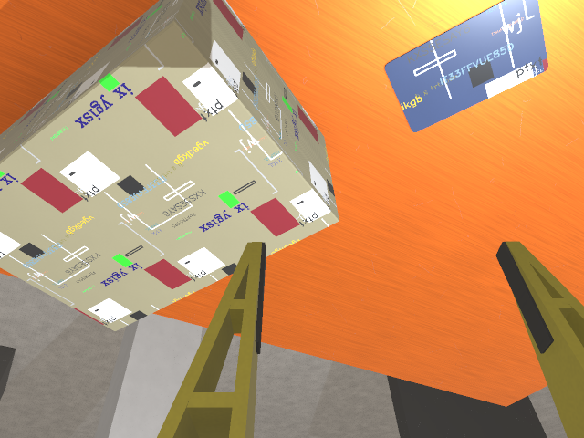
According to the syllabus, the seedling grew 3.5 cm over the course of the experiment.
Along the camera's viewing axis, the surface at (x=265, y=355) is 223.9 cm out.
